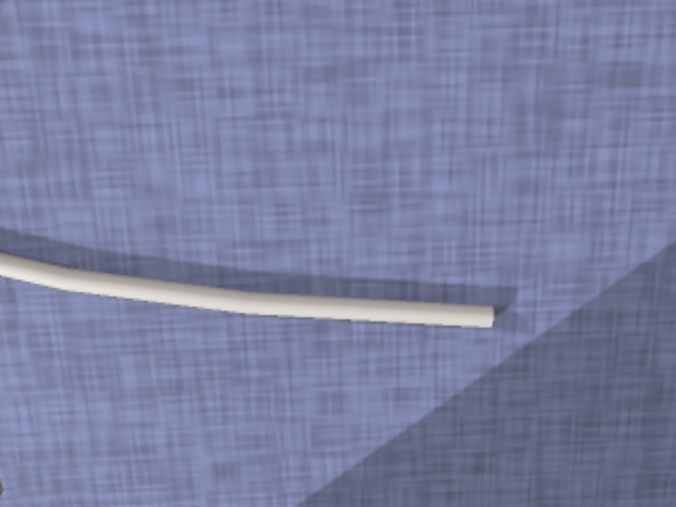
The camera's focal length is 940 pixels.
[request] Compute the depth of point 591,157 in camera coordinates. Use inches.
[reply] Point 591,157 sits 7.9 inches from the camera.
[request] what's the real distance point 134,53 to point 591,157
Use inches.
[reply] The Euclidean distance from point 134,53 to point 591,157 measures 3.8 inches.
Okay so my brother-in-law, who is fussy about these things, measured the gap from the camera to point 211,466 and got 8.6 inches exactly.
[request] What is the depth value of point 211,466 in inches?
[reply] The range from the camera to point 211,466 is 8.6 inches.
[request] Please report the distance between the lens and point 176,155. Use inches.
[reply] Seen from the camera, point 176,155 lies at a depth of 7.8 inches.
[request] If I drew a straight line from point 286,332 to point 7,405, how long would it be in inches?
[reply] A string stretched from point 286,332 to point 7,405 would measure 2.6 inches.
